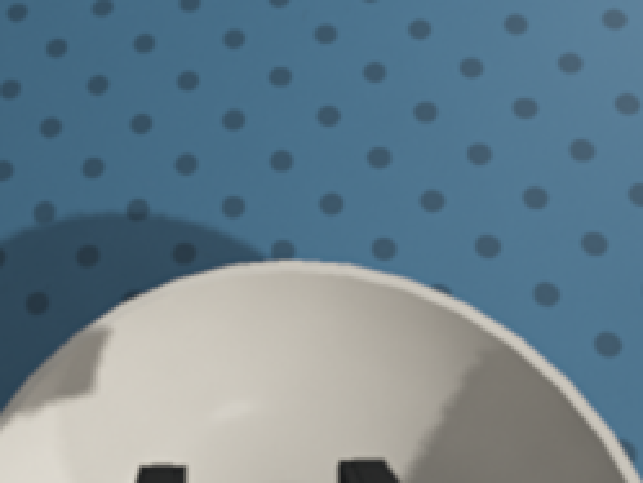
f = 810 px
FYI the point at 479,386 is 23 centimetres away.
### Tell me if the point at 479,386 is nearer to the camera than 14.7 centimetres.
No

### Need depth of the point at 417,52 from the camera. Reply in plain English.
The camera depth at the point at 417,52 is 31 centimetres.

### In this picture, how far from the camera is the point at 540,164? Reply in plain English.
The camera sees the point at 540,164 at a depth of 29.5 centimetres.

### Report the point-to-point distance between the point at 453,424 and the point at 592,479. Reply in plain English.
In the real scene, the point at 453,424 and the point at 592,479 are separated by 4.1 centimetres, point to point.

